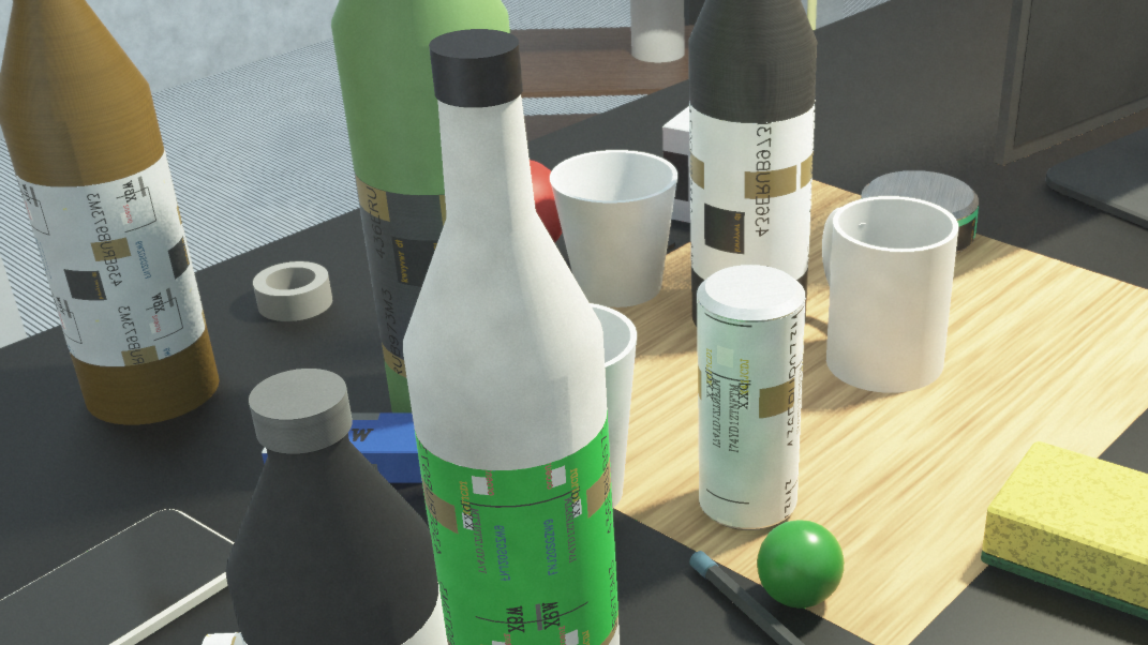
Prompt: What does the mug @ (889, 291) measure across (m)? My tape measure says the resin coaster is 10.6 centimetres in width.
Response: ~0.071 m.

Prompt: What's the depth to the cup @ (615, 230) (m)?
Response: ~0.89 m.

